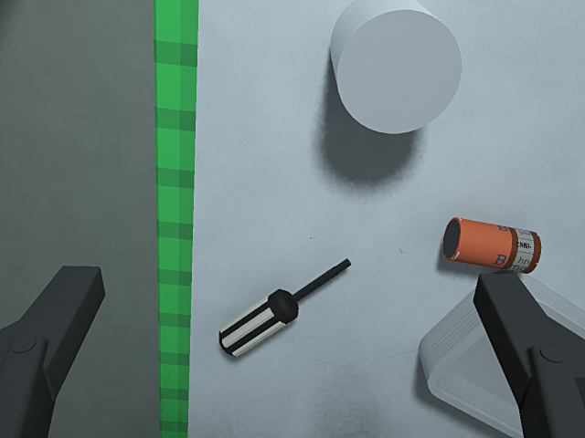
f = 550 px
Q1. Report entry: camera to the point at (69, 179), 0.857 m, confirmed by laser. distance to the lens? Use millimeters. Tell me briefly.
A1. Based on your figure, 857 mm.

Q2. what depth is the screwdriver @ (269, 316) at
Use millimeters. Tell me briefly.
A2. Depth: 291 mm.

